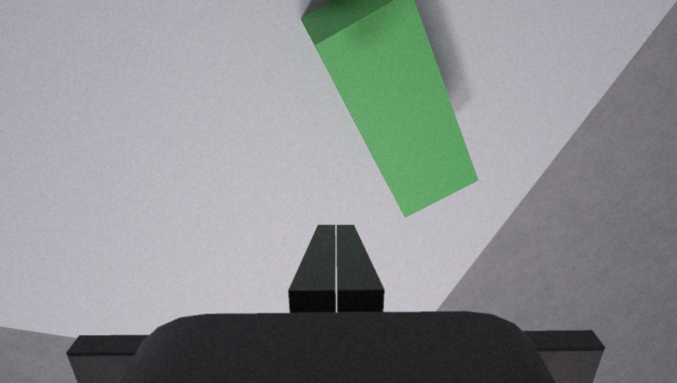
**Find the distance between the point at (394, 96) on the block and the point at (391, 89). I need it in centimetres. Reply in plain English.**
Around 0.5 cm, point to point.

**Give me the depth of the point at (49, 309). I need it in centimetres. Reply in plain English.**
Roughly 36.7 cm from the viewpoint.

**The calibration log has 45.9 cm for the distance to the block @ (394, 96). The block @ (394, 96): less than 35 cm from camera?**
No.

